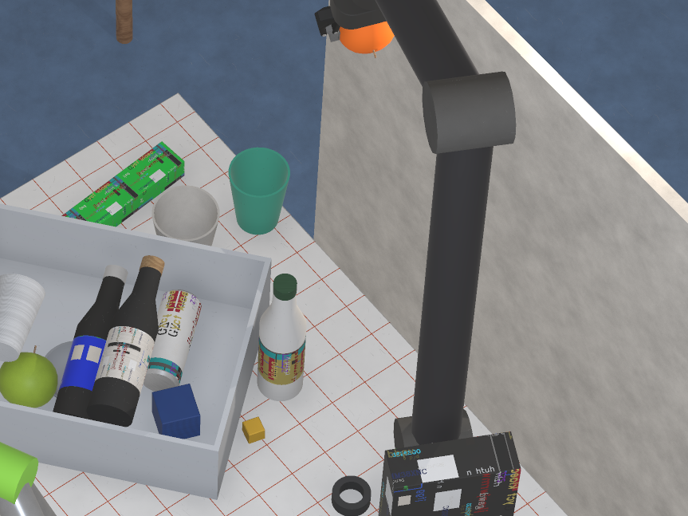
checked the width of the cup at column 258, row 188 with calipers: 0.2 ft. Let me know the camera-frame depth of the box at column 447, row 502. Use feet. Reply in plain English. 12.2 ft.
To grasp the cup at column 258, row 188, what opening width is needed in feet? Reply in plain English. 0.2 ft, going by the figure you gave.
